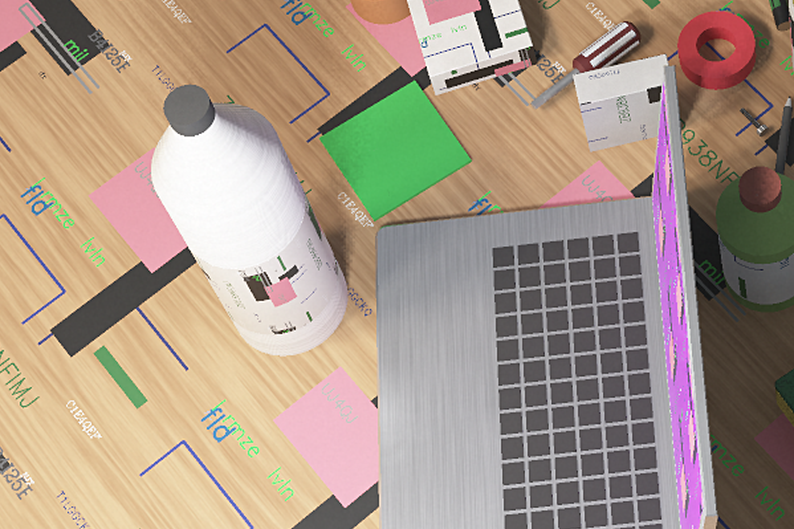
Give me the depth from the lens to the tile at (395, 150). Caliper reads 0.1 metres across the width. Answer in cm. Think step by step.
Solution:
Actual span = 10.0 cm, as given
Edge pixels: (346, 180), (442, 120)
Apparent span = sqrt((442 - 346)^2 + (180 - 120)^2) = 113 px
Focal length: about 2310 px
Depth = focal length * actual span / apparent span = 2310 * 10.0 / 113 = 204.4 cm
